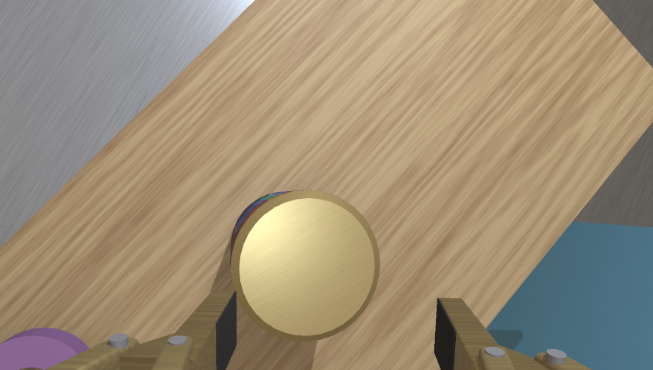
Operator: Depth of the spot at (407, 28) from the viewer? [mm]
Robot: 365 millimeters
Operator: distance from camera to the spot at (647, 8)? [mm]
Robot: 1307 millimeters
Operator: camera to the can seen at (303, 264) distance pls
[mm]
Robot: 235 millimeters
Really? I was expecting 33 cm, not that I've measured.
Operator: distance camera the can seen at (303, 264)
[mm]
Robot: 235 millimeters
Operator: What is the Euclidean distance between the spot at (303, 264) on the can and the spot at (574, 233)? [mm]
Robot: 795 millimeters
